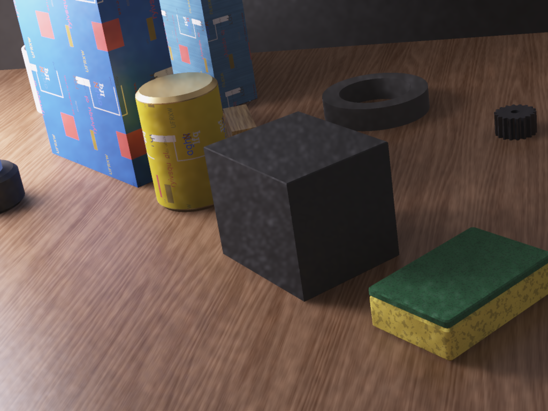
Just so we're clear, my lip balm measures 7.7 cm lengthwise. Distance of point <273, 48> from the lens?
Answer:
Approximately 166.1 cm.
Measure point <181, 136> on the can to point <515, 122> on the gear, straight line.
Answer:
Approximately 31.5 cm.
